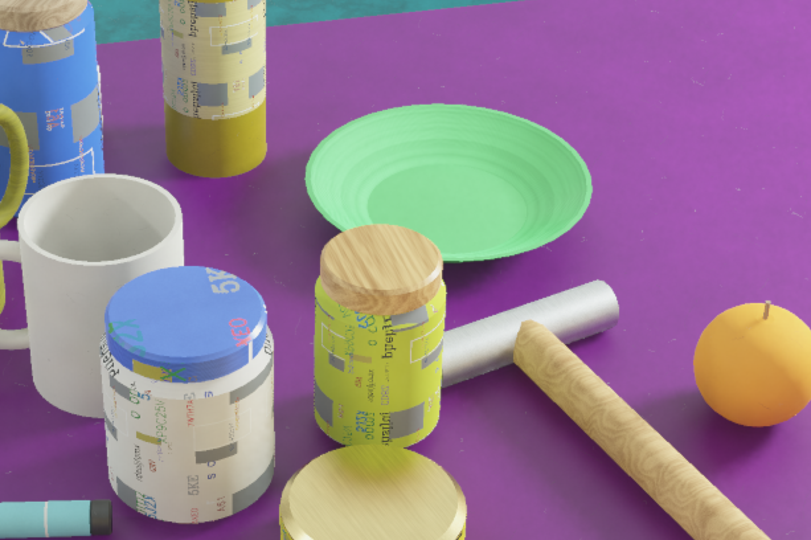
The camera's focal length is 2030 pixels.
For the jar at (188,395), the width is 3 inches.
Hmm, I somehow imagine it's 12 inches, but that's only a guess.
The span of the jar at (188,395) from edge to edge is 3 inches.
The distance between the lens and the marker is 37 inches.
